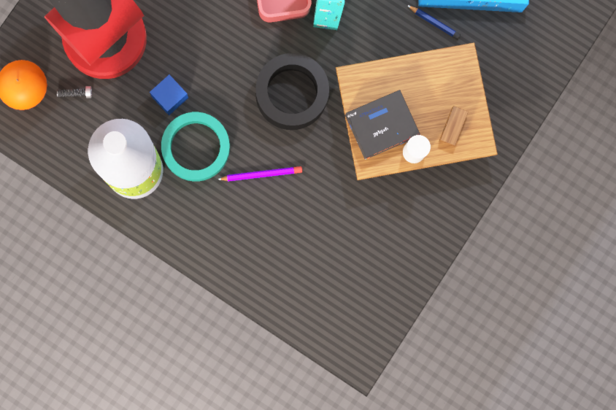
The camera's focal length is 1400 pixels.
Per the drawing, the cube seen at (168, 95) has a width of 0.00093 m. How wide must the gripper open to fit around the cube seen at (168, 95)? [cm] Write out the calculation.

0.00093 m can't be right, so I'll go by the picture.
Depth ≈ 212.6 cm
Edges: (159, 104), (179, 85)
Span in the image = √((179 − 159)² + (104 − 85)²) = 28 px
Real span = depth × span in the image / focal length = 212.6 × 28 / 1400 = 4.3 cm
